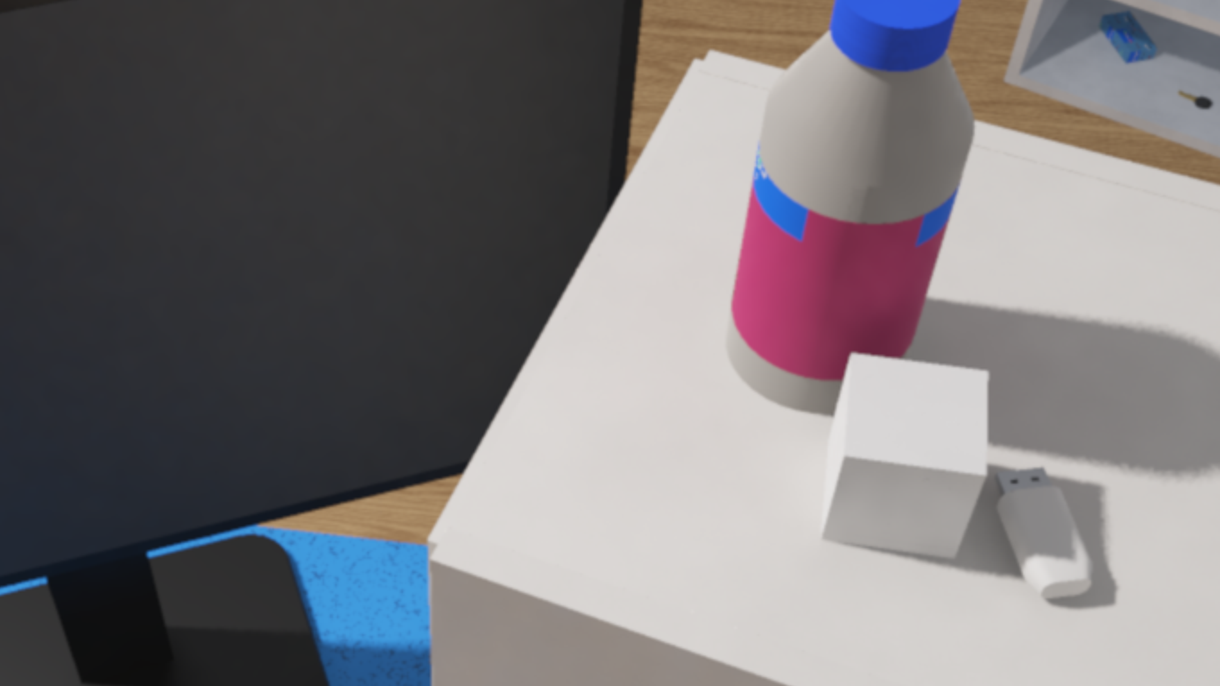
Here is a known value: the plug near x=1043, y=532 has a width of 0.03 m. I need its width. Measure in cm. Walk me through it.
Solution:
Actual size ~ 3.0 cm (from the question)
So the width is 3.0 cm.
